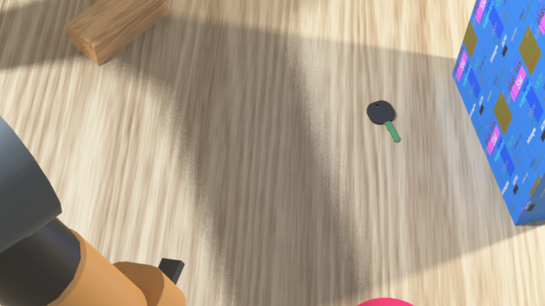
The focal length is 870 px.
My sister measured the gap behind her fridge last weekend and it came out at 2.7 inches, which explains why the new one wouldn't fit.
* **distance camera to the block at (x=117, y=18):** 37 inches.
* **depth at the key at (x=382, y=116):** 36 inches.
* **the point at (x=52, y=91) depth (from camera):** 37 inches.
